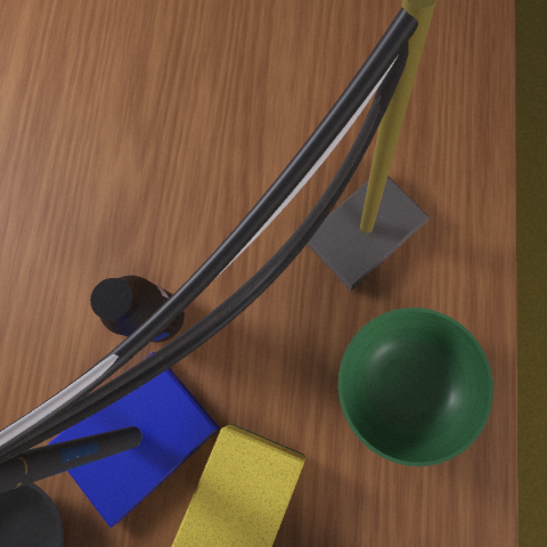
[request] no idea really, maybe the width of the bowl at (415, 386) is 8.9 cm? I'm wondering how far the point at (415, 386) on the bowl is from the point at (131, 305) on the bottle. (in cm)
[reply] 24
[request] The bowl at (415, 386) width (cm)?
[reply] 12
